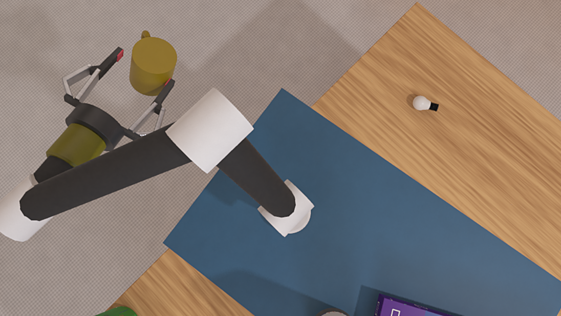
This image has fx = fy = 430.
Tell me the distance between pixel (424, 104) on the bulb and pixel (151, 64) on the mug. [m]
It's about 0.512 meters.
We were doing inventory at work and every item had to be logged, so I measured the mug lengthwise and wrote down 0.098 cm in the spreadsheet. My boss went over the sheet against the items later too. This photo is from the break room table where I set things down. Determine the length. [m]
0.098 cm can't be right. It looks like about 0.098 meters.
